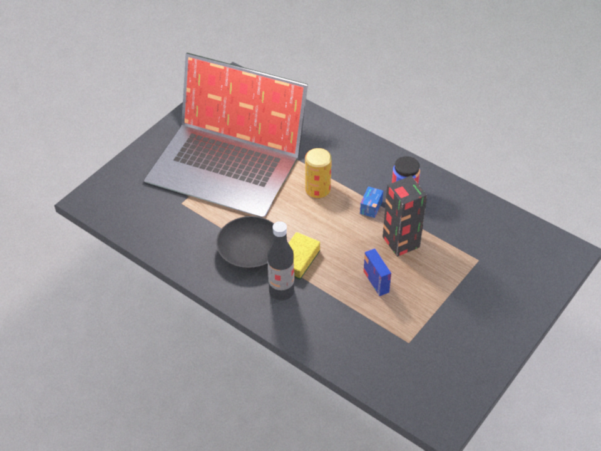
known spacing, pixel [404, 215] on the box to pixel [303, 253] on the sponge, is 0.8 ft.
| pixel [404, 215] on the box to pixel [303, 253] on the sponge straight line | 0.8 ft. |
